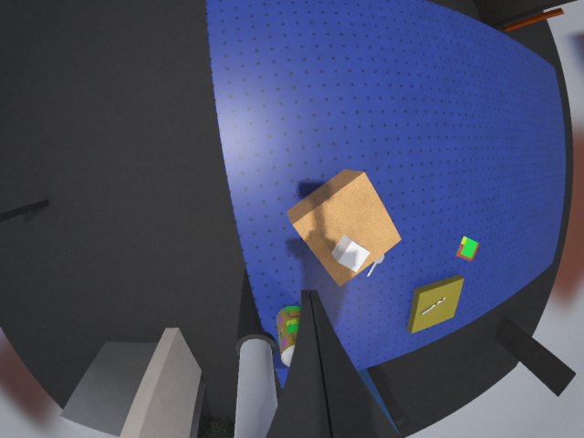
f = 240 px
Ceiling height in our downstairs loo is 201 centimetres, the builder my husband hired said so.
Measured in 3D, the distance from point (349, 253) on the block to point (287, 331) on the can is 19 centimetres.
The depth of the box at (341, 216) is 34 centimetres.
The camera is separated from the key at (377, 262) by 46 centimetres.
